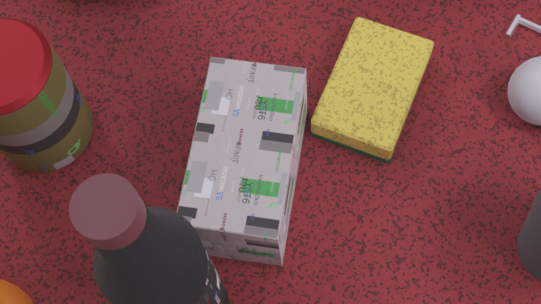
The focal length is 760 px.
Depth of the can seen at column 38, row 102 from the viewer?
It's about 49.4 centimetres away.
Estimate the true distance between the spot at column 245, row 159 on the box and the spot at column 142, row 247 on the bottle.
16.1 centimetres or so.
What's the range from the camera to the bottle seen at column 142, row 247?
I'd estimate 34.8 centimetres.
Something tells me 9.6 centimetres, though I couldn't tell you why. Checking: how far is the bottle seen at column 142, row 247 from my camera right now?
Approximately 34.8 centimetres.
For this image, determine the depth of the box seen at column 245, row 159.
The box seen at column 245, row 159 sits about 49.9 centimetres away.
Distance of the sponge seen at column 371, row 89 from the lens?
Estimated at 56.4 centimetres.
